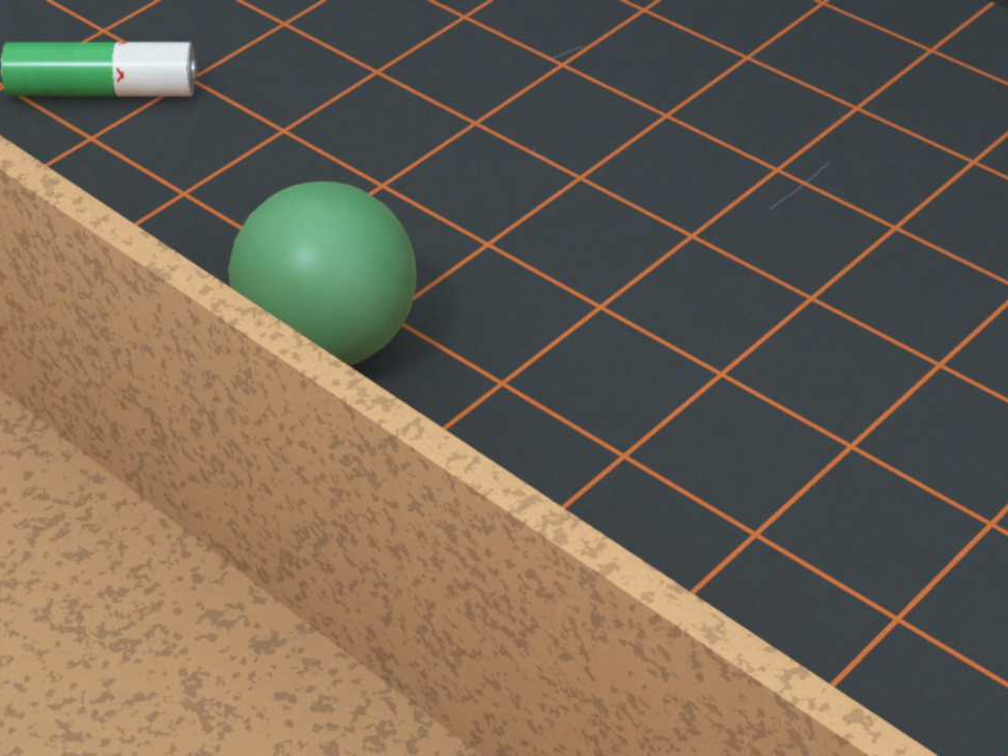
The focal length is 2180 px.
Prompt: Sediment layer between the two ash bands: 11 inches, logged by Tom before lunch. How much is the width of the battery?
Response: approx. 0.5 inches

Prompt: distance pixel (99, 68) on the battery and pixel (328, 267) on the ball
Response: approx. 5.3 inches

